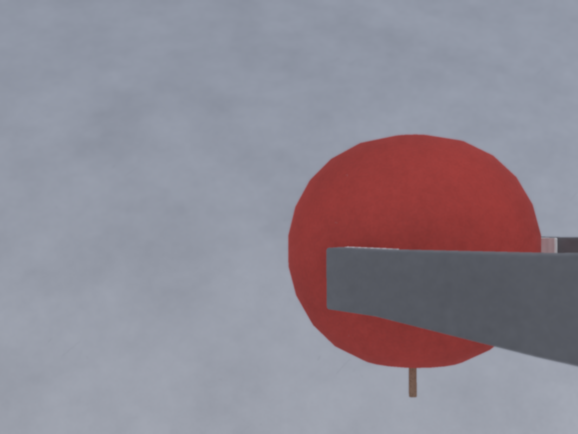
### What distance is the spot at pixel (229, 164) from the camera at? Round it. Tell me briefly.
Roughly 0.67 m from the viewpoint.

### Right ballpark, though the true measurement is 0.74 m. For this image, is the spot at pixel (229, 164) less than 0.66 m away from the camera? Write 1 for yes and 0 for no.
0

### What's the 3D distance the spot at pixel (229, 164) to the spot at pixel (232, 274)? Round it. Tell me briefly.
It comes to 0.14 m.

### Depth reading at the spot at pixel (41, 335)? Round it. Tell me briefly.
The depth is 0.6 m.

